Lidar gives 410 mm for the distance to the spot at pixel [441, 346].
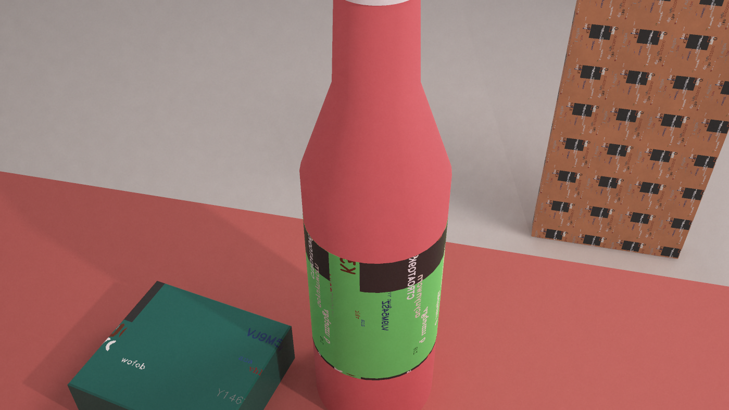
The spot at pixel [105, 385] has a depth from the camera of 357 mm.
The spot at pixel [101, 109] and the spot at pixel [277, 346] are 2021 mm apart.
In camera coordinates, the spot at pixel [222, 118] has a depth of 2175 mm.
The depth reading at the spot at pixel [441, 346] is 410 mm.
